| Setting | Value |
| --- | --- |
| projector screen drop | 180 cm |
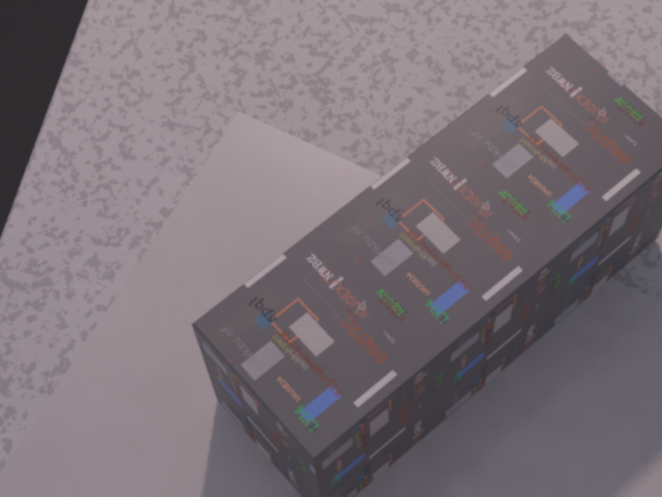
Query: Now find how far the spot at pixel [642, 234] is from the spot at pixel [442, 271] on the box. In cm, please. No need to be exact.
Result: 11 cm
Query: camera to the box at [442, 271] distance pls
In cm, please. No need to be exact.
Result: 51 cm
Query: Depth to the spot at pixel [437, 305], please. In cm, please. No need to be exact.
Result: 51 cm
